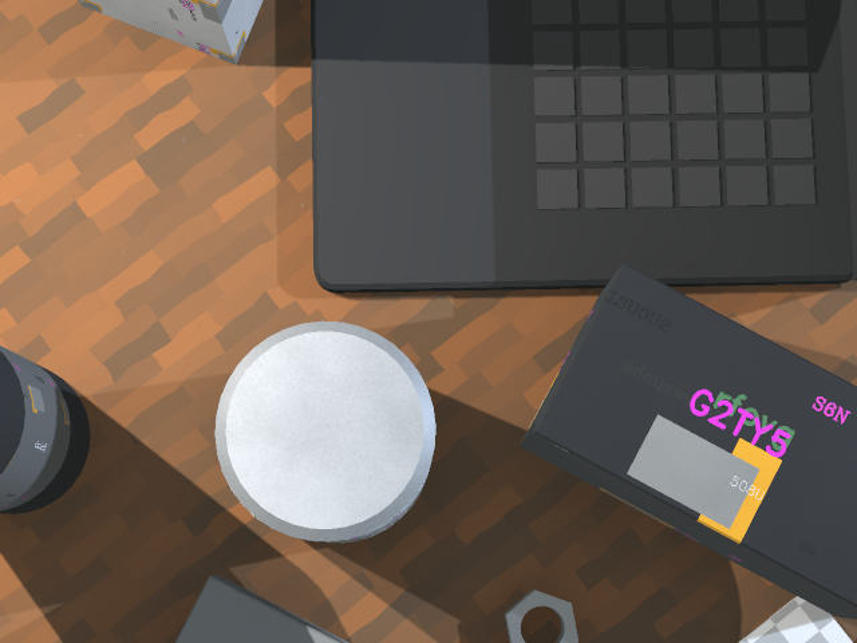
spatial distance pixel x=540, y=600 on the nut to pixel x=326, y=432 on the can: 14cm
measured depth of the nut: 65cm
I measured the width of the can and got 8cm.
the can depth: 61cm
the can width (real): 8cm
